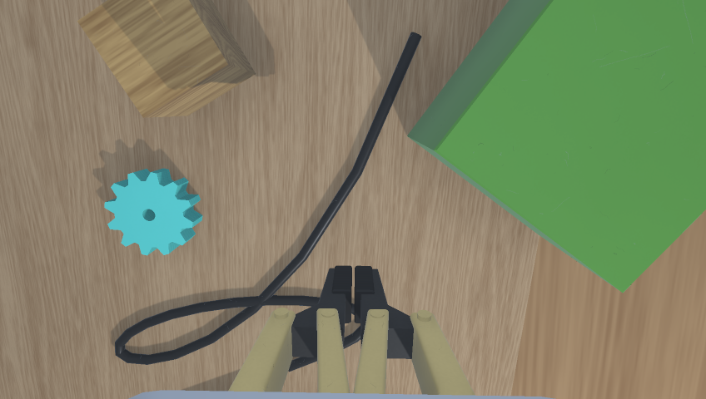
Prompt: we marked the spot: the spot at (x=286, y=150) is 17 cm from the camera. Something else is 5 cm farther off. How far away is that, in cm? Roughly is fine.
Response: 22 cm

